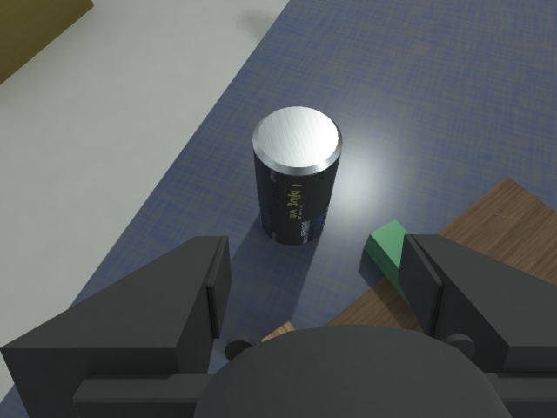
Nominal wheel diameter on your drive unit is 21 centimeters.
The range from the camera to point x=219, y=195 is 38 centimeters.
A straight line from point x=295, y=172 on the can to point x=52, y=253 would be 111 centimeters long.
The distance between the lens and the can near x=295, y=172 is 25 centimeters.
